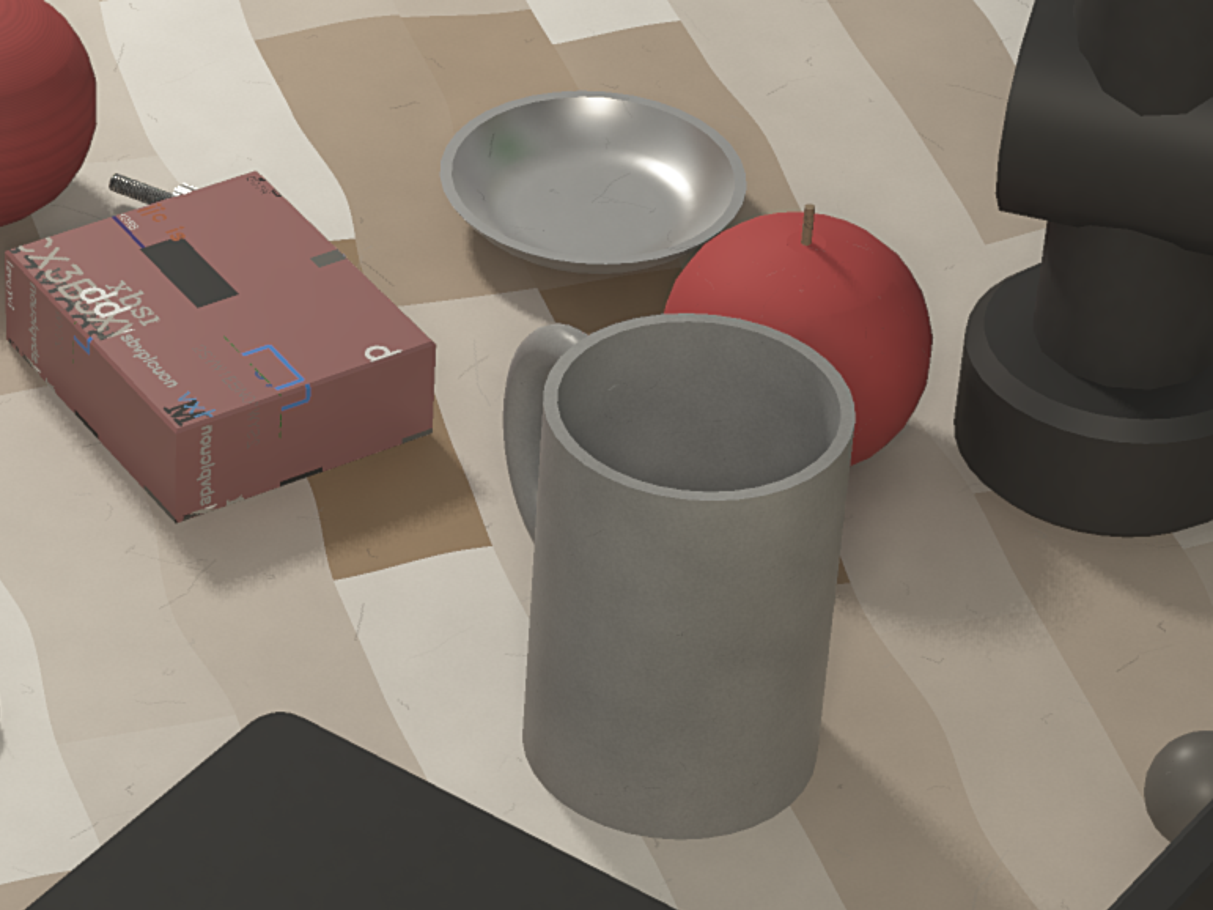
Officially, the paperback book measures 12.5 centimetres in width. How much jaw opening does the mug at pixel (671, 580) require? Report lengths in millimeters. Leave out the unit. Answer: 65
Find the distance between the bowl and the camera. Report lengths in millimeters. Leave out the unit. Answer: 1266
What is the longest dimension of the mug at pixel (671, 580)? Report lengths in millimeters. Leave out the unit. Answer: 115
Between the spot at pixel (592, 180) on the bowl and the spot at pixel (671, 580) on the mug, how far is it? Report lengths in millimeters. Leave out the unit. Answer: 258
